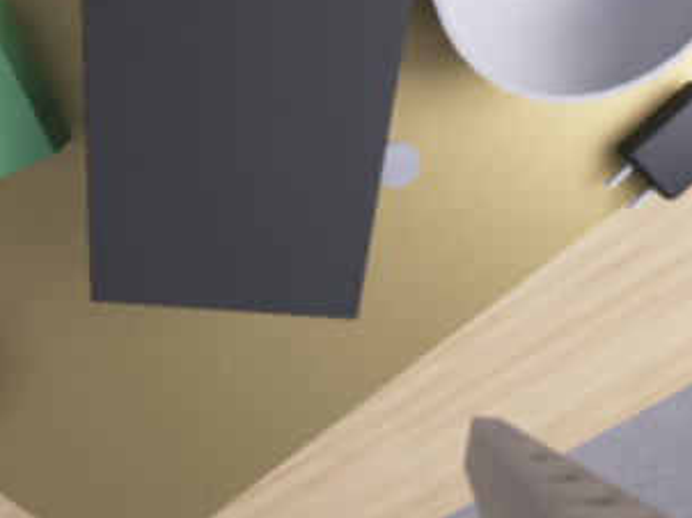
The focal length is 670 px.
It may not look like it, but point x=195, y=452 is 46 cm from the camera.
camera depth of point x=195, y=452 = 46 cm
